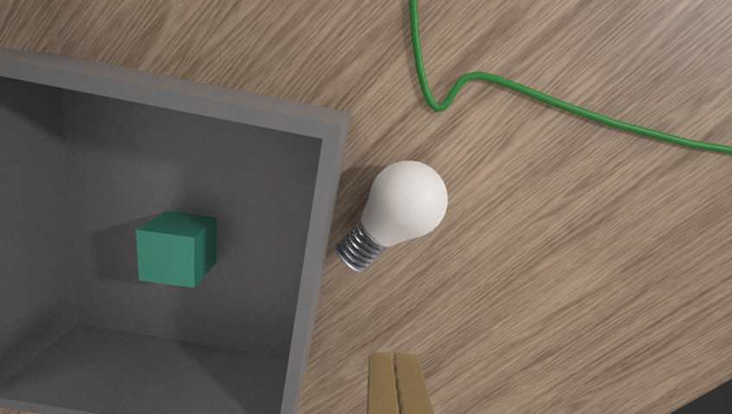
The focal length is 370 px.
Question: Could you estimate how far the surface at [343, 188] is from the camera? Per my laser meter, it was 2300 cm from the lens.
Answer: 2300 cm can't be right. It looks like about 25.7 cm.

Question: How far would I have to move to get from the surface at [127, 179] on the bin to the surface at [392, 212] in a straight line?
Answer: 18.5 cm

